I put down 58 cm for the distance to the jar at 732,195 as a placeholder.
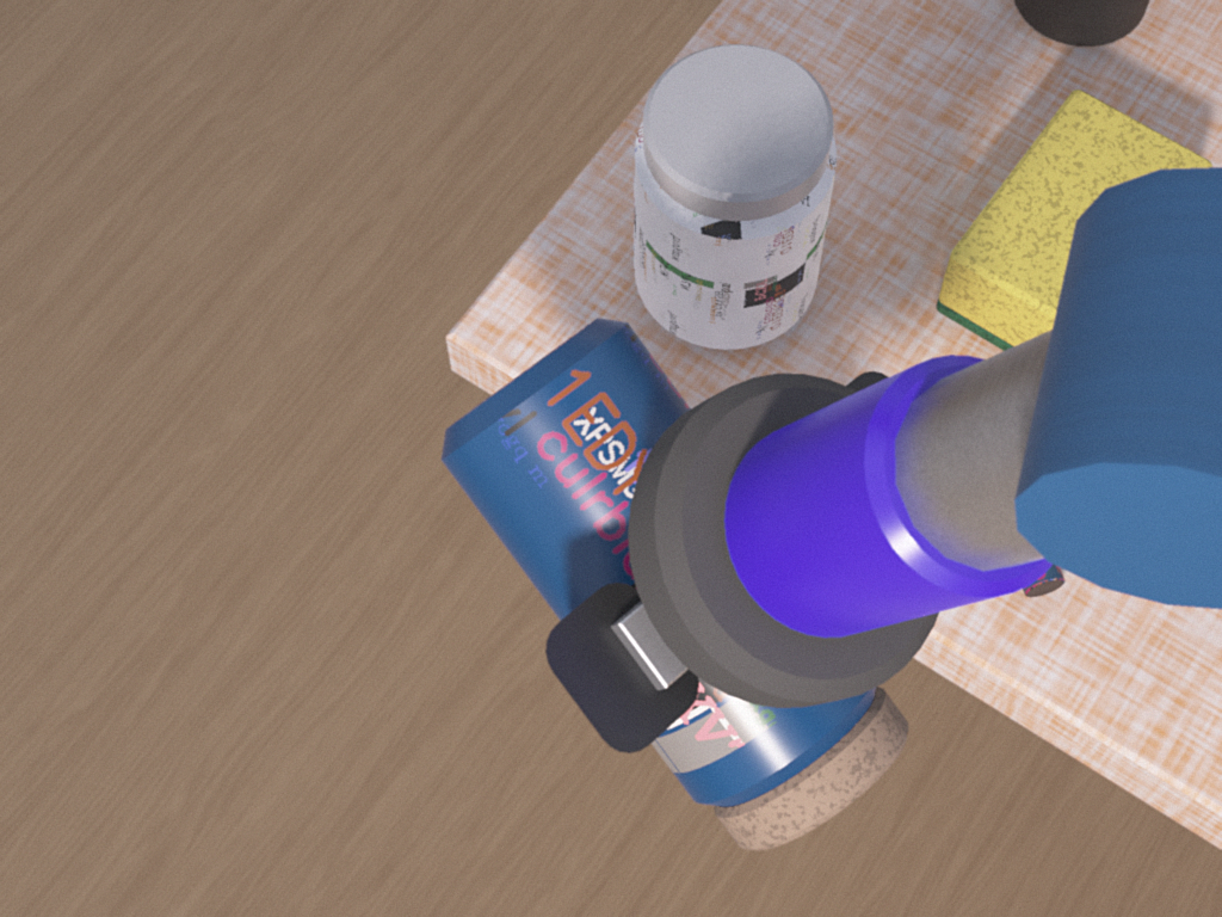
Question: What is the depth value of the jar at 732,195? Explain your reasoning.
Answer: Actual size ≈ 6.4 cm
Edge pixels: (635, 197), (831, 197)
Size in pixels = 831 - 635 = 196 px
Focal length ≈ 1980 px
Distance = focal length × actual size / size in pixels = 1980 × 6.4 / 196 = 64.7 cm
